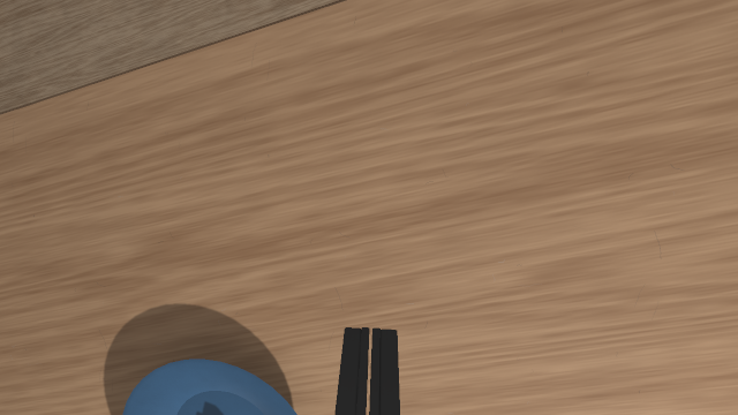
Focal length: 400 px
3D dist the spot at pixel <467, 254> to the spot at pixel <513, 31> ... 0.121 m.
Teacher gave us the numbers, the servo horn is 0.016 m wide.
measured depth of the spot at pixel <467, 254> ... 0.232 m.
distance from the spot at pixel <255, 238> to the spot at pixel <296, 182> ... 0.046 m.
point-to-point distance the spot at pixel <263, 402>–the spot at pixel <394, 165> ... 0.175 m.
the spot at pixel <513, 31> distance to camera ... 0.207 m.
